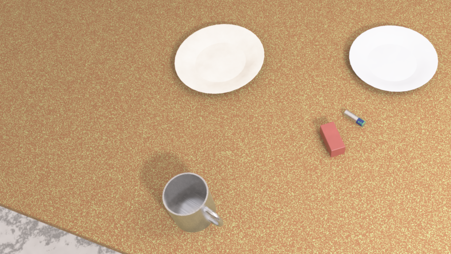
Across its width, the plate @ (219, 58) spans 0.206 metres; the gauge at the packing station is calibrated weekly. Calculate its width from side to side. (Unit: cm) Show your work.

True span ≈ 20.6 cm (as stated)
No estimate is needed, so the answer is 20.6 cm.
